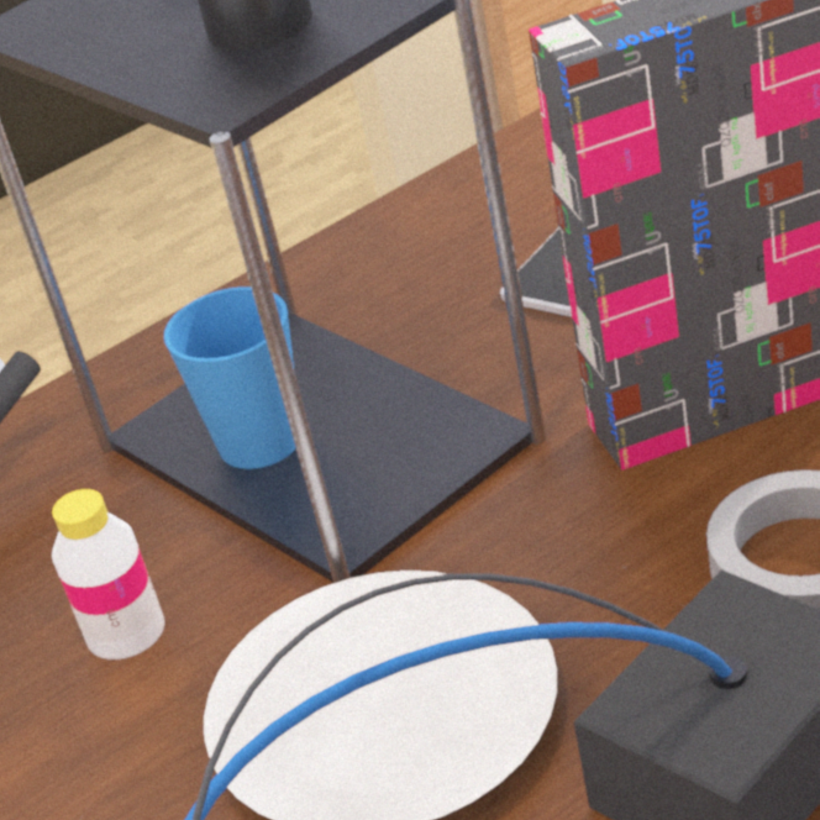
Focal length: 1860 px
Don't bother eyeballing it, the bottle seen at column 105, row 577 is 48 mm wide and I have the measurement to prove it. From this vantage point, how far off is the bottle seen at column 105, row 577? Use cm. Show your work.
True size ~ 4.8 cm (given)
Edge pixels: (64, 588), (141, 559)
Size in the image = sqrt((141 - 64)**2 + (588 - 559)**2) = 82 px
Distance from the camera = focal length * true size / size in the image = 1860 * 4.8 / 82 = 108.9 cm
